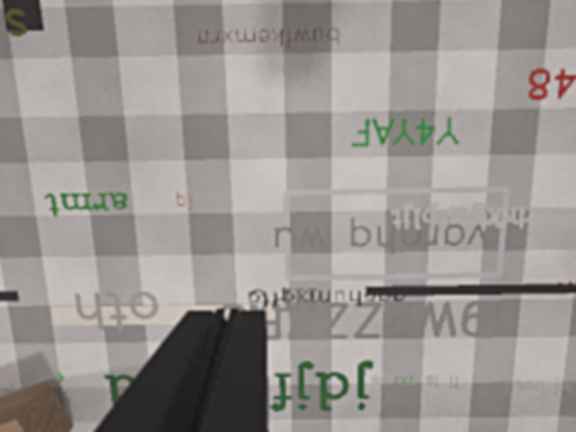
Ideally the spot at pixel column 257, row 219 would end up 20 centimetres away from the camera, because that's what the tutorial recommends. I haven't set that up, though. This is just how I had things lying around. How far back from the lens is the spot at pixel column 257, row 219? 17.3 centimetres
